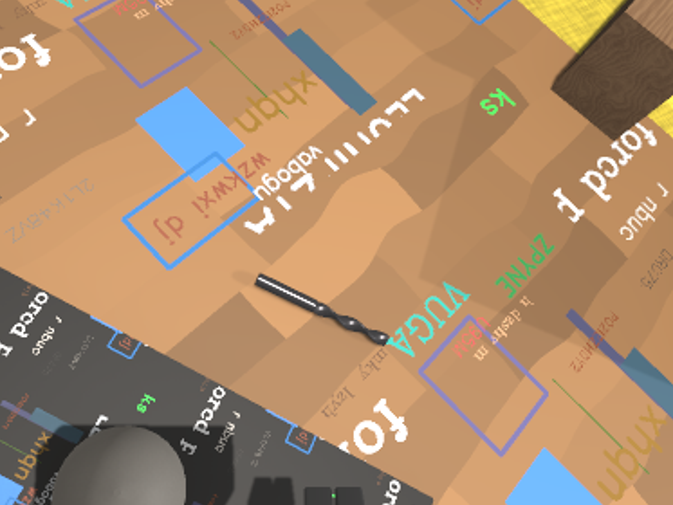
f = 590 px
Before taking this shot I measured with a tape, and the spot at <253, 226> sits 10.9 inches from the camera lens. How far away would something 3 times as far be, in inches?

32.7

